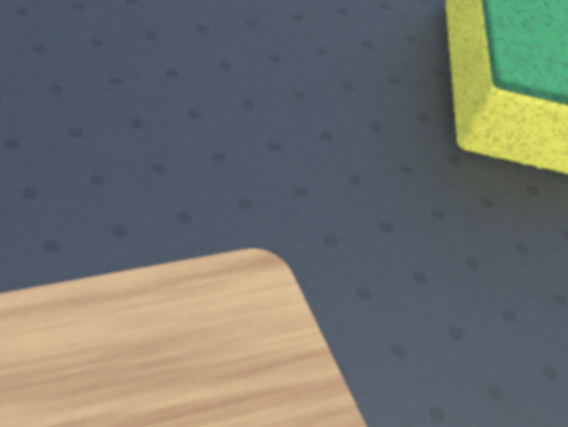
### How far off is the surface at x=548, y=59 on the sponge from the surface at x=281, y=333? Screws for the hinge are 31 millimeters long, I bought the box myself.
158 millimeters

